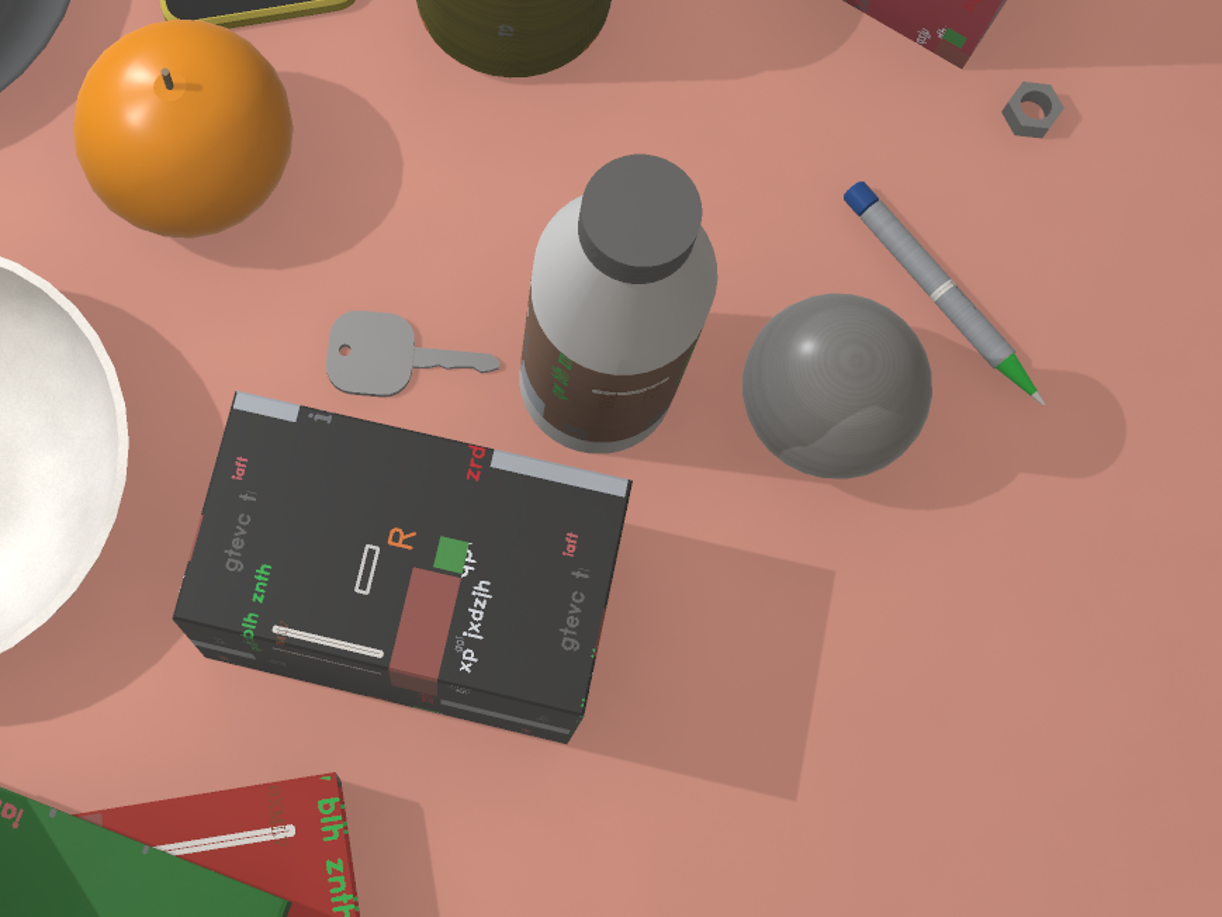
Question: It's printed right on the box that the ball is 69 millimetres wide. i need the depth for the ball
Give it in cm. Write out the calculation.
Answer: Physical span = 6.9 cm (given)
Edges: (743, 386), (931, 386)
Span in pixels = 931 - 743 = 188 px
Focal length ≈ 1900 px
Depth = focal length · physical span / span in pixels = 1900 · 6.9 / 188 = 69.7 cm
